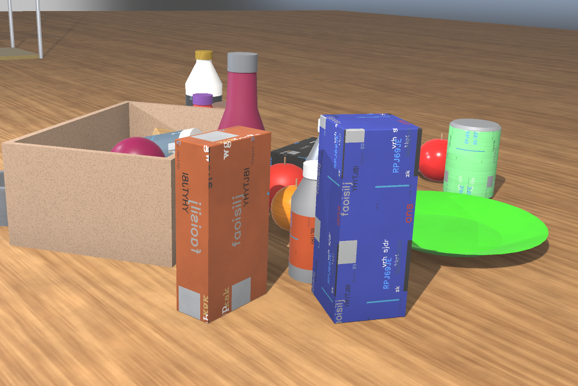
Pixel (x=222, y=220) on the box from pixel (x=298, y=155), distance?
approx. 53.3 cm

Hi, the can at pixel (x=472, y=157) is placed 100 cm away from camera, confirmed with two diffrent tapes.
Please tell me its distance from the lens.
100 cm

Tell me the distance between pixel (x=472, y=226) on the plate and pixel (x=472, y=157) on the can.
approx. 13.4 cm

